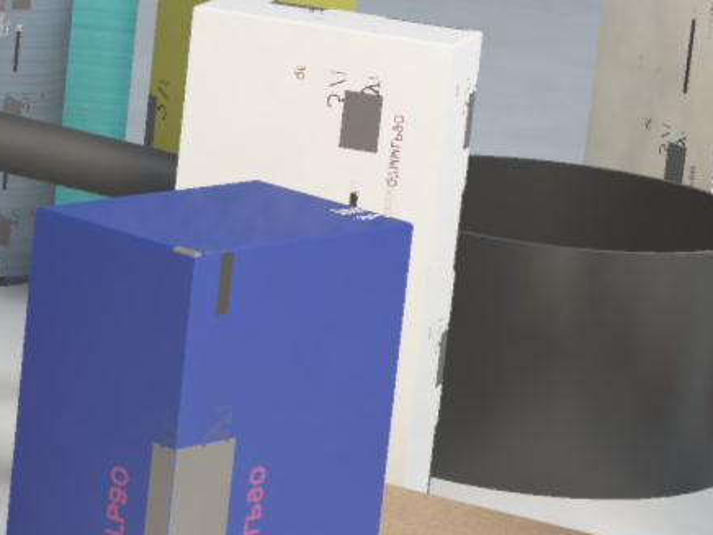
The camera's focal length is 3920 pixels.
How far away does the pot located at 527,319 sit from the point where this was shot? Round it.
144 cm

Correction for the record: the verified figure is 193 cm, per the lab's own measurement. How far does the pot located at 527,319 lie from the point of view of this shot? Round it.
193 cm

